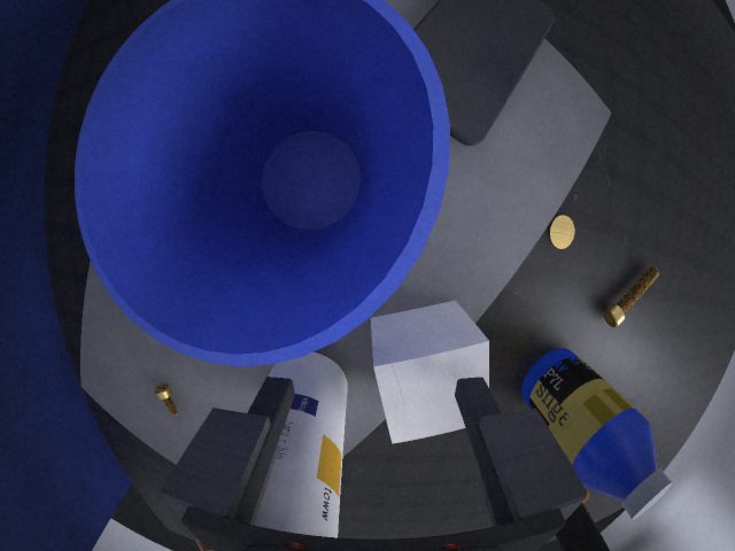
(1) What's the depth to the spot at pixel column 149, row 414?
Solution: 202 mm.
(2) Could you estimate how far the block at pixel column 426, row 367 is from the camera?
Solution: 123 mm.
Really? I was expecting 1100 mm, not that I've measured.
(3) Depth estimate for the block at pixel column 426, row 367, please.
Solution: 123 mm.
